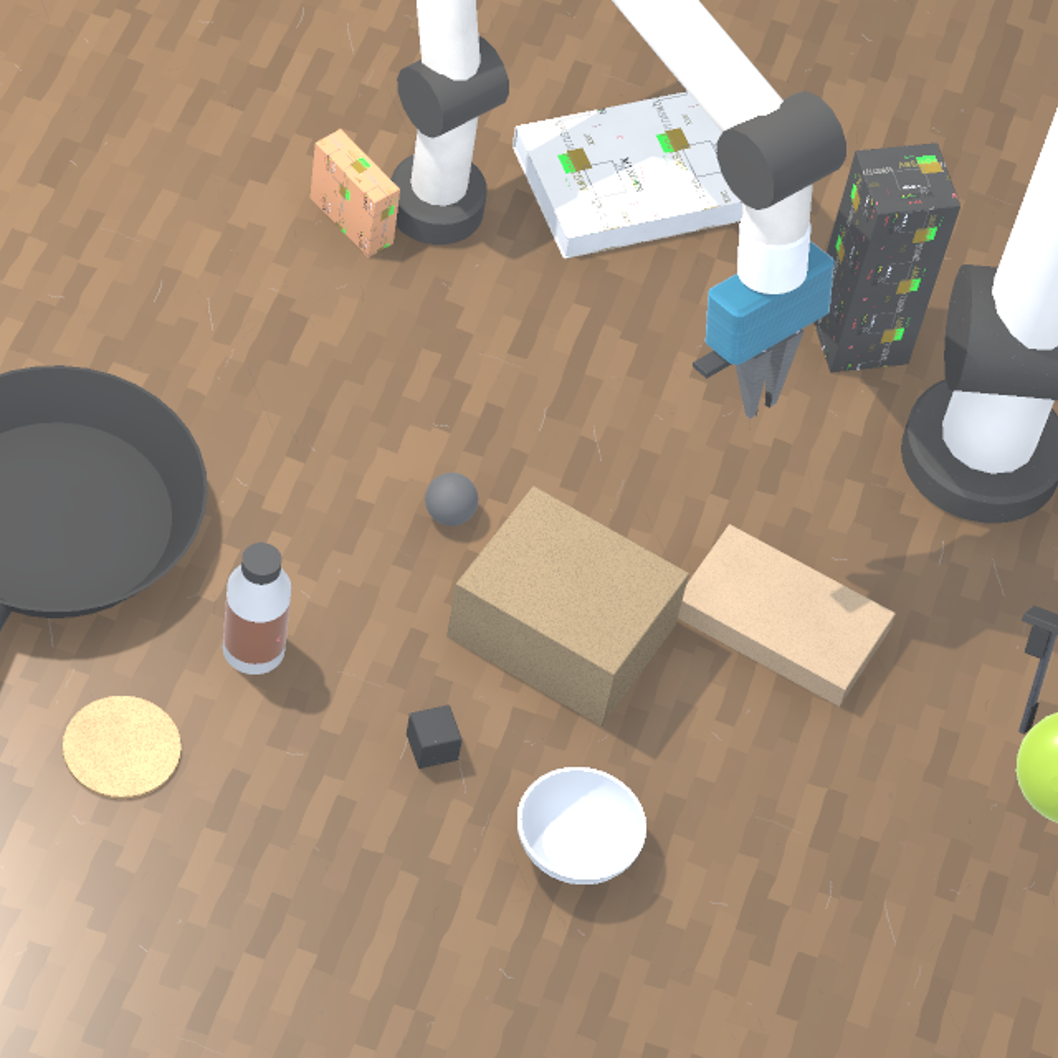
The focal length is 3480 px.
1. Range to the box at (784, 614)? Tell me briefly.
The camera is 2.75 m from the box at (784, 614).
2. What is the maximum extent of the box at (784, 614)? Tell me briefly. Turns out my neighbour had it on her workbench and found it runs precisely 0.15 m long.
It's 0.15 m, as stated.
